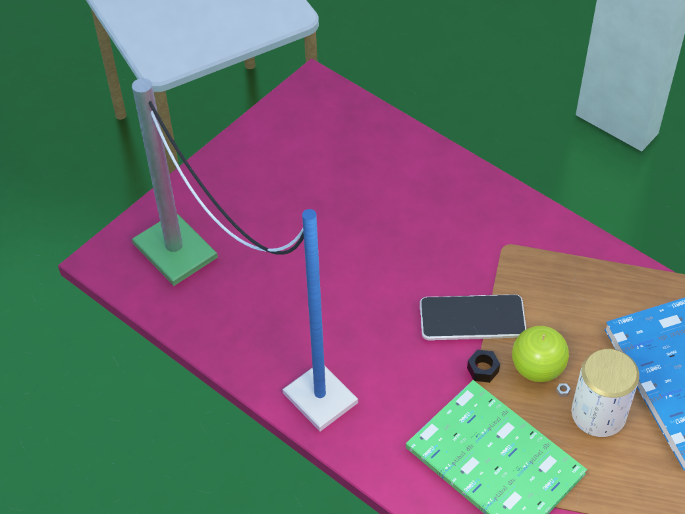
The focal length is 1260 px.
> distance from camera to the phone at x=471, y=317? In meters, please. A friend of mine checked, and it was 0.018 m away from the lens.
0.018 m can't be right. It looks like about 1.78 m.
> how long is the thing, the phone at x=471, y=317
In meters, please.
roughly 0.15 m
